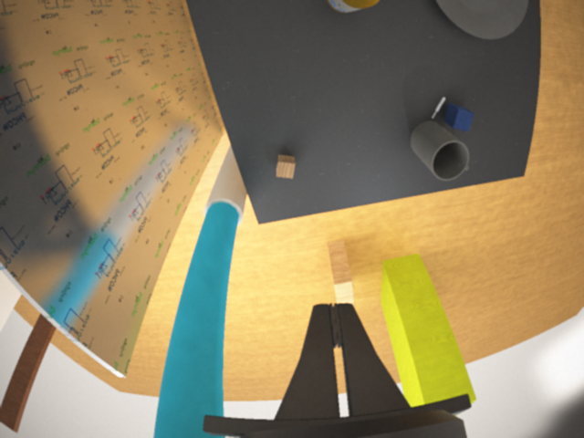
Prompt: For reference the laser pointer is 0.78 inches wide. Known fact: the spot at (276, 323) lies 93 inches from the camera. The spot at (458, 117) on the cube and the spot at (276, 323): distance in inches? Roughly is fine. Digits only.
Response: 88

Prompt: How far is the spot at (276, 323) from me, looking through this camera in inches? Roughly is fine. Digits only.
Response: 93

